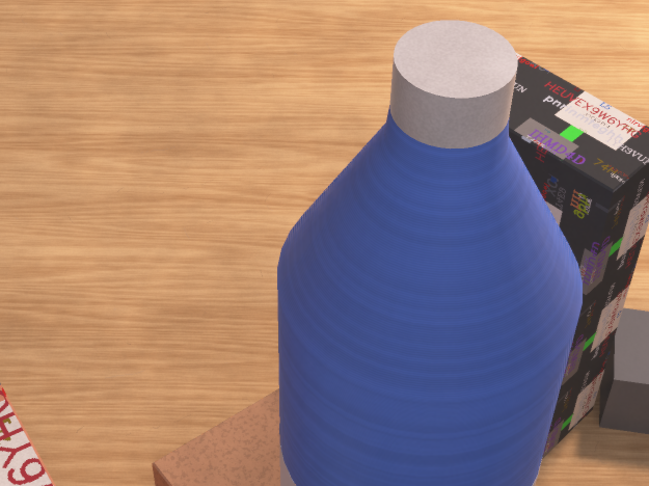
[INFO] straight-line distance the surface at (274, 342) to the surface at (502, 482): 28cm
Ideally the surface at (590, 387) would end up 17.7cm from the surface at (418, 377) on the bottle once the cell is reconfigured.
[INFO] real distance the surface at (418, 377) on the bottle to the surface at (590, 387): 28.1cm
